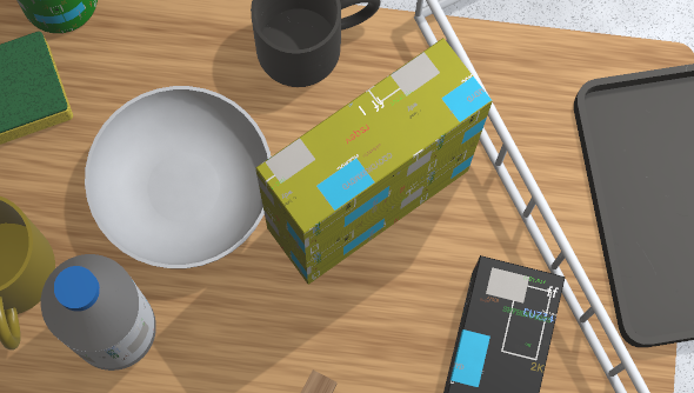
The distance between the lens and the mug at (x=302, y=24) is 132.5 centimeters.
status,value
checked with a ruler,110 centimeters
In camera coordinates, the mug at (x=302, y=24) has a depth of 110 centimeters.
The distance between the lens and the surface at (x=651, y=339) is 103.7 centimeters.
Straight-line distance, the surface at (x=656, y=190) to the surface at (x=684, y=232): 3.5 centimeters.
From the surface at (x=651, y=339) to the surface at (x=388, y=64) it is 26.4 centimeters.
